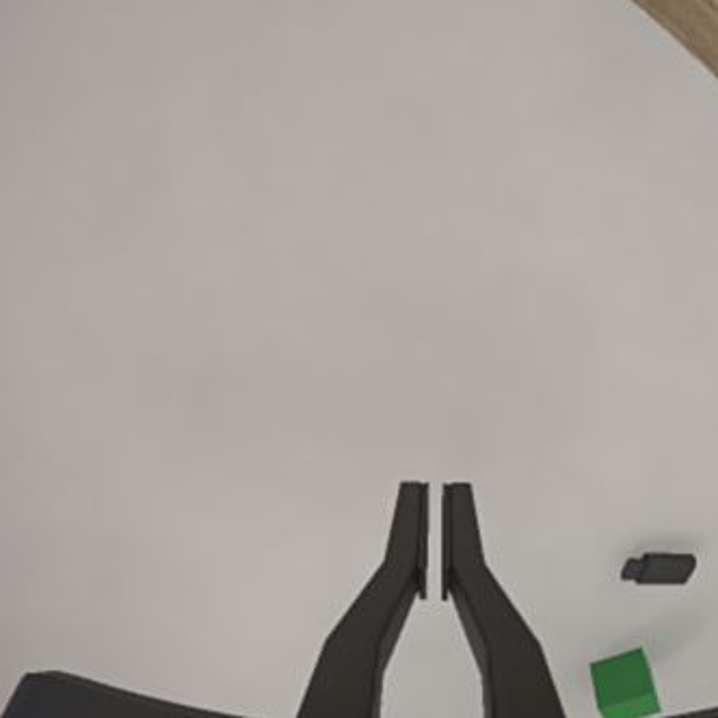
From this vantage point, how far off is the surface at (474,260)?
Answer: 18 cm.
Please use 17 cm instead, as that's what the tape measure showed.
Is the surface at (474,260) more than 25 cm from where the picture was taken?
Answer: No.
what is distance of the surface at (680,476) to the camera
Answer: 19 cm.
